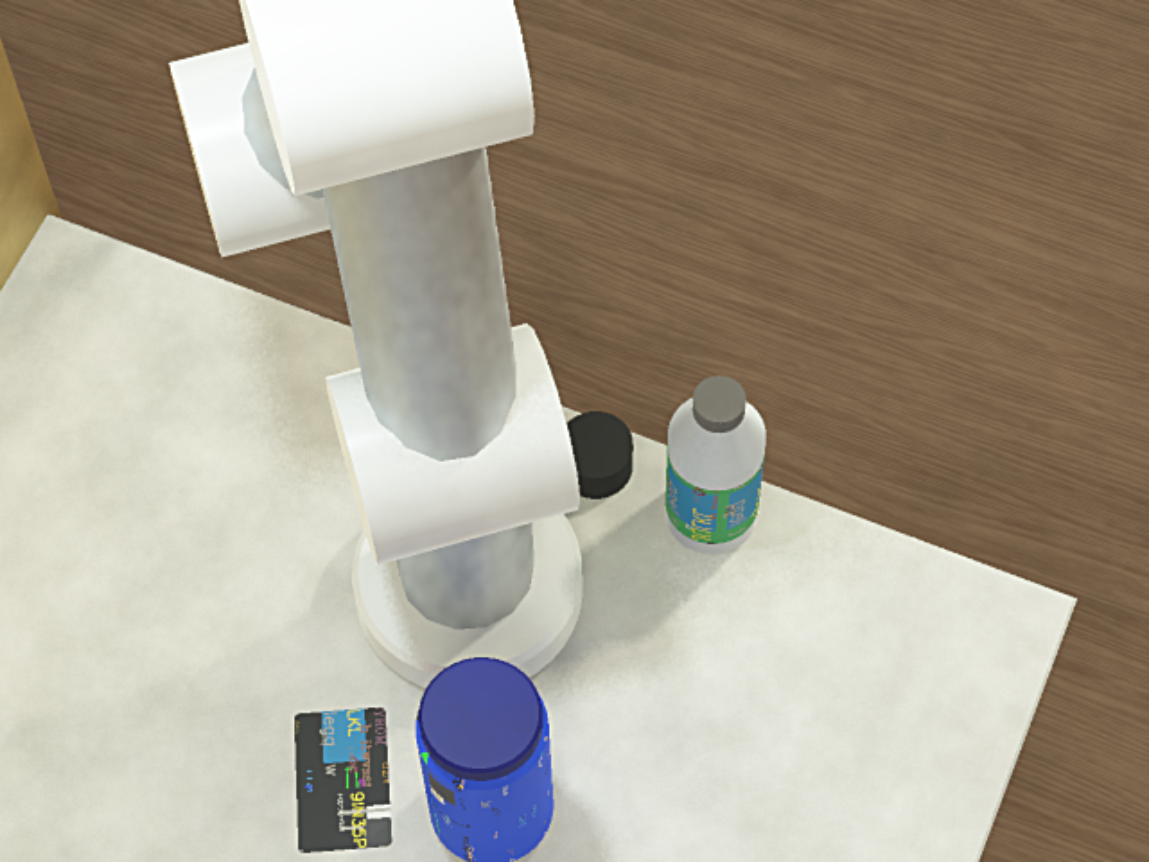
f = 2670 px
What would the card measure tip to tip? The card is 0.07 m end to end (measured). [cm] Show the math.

True size ≈ 7.0 cm (as stated)
Answer: 7.0 cm
